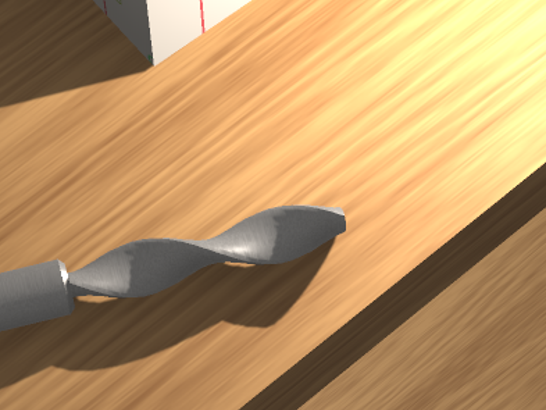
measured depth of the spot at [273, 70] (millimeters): 427
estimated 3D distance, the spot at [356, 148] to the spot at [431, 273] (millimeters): 24
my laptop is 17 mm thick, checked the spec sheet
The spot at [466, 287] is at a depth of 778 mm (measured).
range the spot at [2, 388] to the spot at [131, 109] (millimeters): 56
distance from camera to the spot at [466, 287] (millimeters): 778
